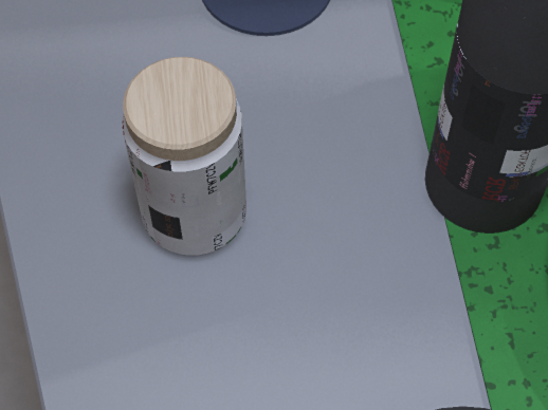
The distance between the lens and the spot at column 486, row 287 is 26.7 inches.
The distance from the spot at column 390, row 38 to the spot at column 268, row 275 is 8 inches.
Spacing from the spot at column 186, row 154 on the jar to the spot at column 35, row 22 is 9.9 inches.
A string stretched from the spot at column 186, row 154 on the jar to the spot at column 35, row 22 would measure 9.9 inches.
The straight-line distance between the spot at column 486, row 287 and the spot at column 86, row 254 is 9.8 inches.
